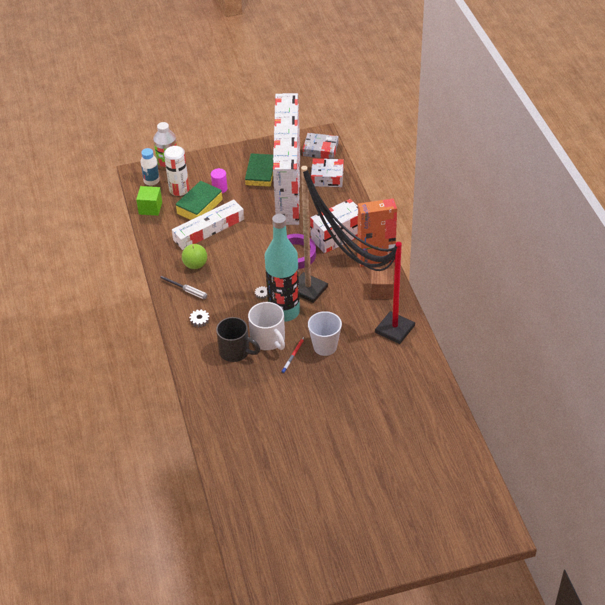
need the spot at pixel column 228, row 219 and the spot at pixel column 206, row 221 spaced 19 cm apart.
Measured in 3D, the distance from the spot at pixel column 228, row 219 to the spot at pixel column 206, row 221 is 6 cm.
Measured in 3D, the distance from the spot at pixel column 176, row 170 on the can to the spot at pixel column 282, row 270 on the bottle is 54 cm.
